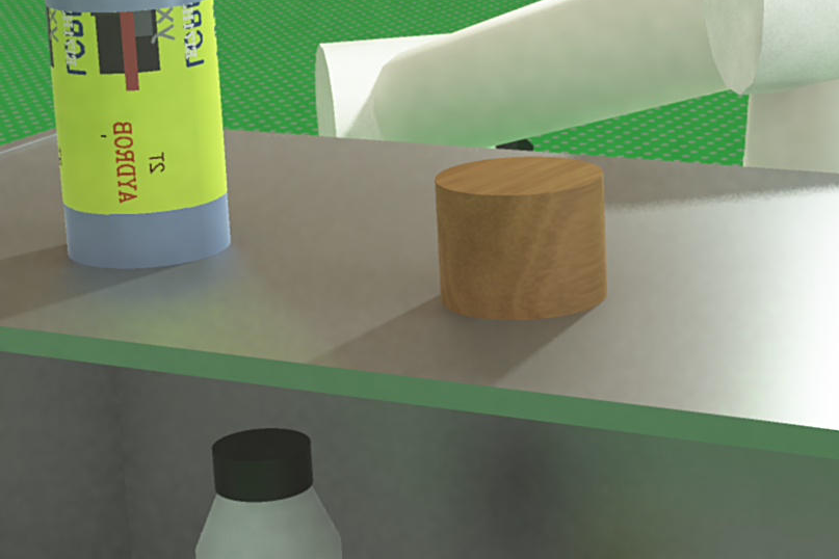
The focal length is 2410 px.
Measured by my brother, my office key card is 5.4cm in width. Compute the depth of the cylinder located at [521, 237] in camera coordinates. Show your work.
Real size ≈ 4.1 cm
Edges: (437, 241), (604, 235)
Size in the image = √((604 − 437)² + (241 − 235)²) = 167 px
Depth = focal length × real size ÷ size in the image = 2410 × 4.1 ÷ 167 = 59.2 cm
